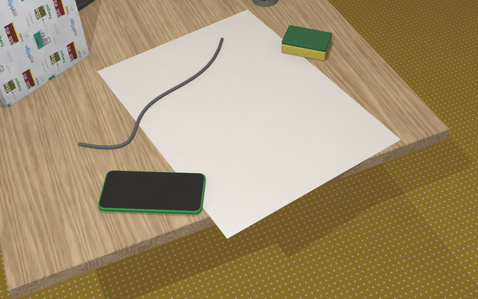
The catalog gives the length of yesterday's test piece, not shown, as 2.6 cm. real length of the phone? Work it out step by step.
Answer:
Distance from the camera ≈ 90.4 cm
Opposite edges: (102, 190), (203, 194)
Apparent span = √((203 - 102)² + (194 - 190)²) = 101 px
Focal length ≈ 590 px
Real span = distance from the camera · apparent span / focal length = 90.4 · 101 / 590 = 15.5 cm
